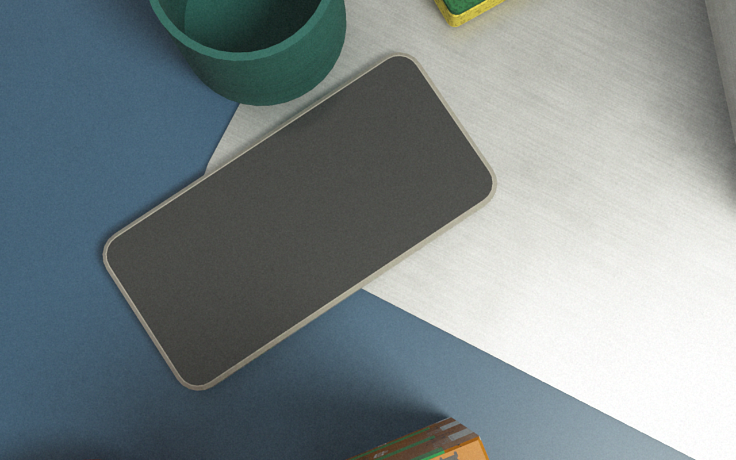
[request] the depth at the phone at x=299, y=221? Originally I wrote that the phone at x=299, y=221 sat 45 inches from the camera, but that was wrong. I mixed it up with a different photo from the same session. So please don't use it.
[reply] About 21.3 inches.
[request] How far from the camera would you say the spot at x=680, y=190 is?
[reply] About 21.5 inches.
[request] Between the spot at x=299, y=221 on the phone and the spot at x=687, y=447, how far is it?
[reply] About 7.1 inches.
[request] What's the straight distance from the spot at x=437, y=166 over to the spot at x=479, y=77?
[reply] About 1.7 inches.
